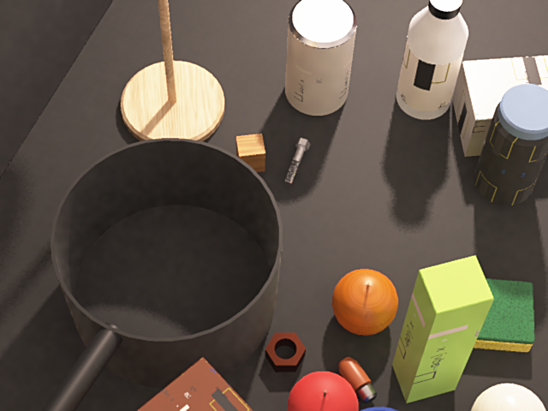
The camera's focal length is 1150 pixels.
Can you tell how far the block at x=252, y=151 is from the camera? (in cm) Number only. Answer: 113.8
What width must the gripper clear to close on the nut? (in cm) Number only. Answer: 3.6
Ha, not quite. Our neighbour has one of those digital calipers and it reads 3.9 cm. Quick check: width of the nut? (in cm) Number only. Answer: 3.9
